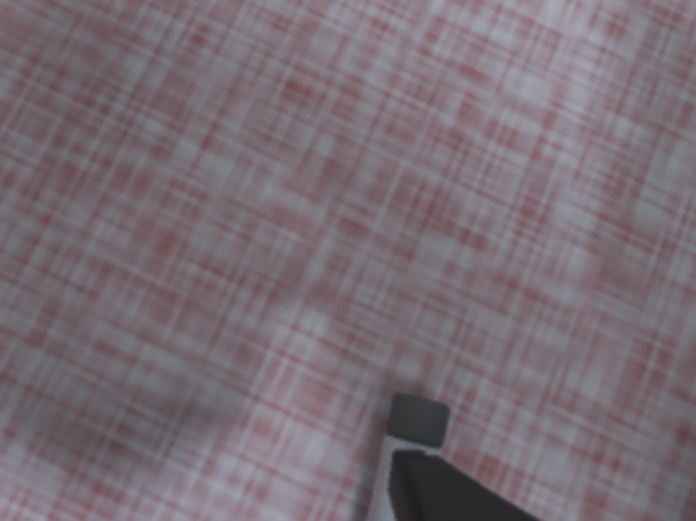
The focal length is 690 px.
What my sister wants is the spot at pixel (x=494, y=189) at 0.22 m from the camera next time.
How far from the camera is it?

Around 0.171 m.

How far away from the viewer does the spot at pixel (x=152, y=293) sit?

0.149 m, roughly.

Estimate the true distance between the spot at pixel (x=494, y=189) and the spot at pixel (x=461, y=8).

0.047 m

